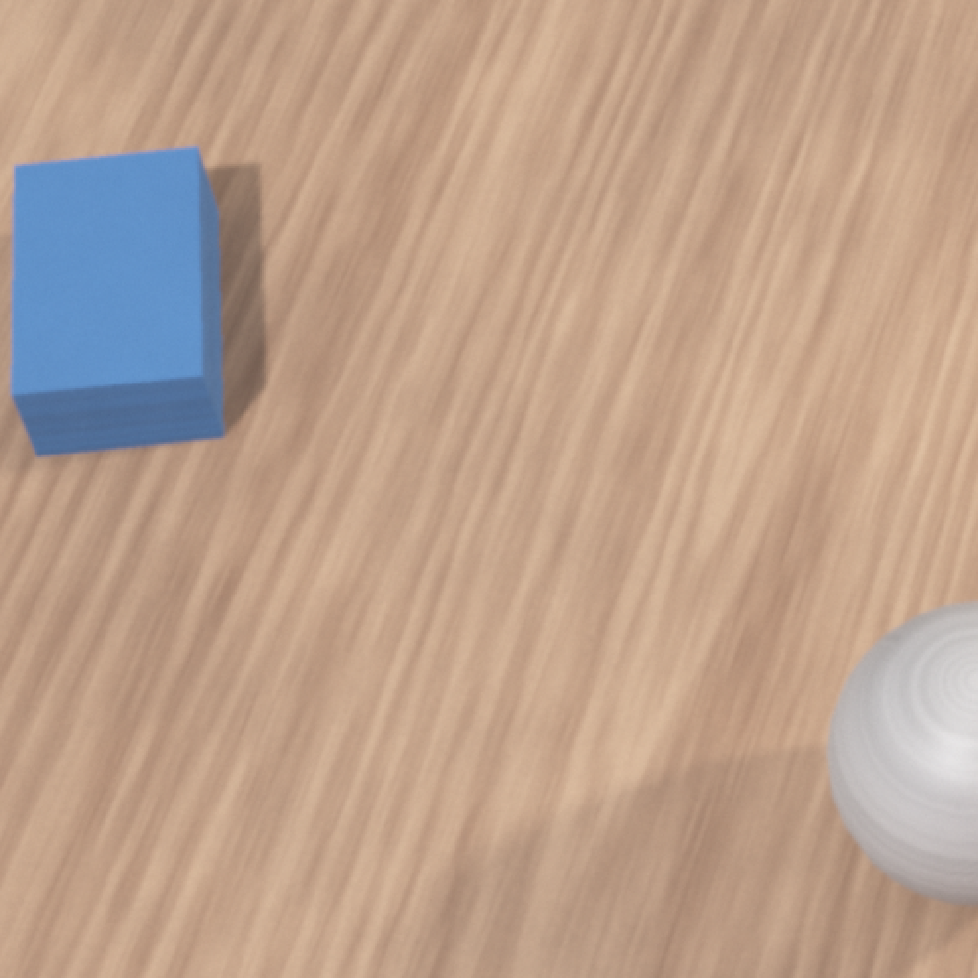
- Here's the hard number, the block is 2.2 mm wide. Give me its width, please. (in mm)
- About 29 mm, going by the photo. Is 2.2 mm a typo?
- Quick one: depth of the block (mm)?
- About 526 mm.
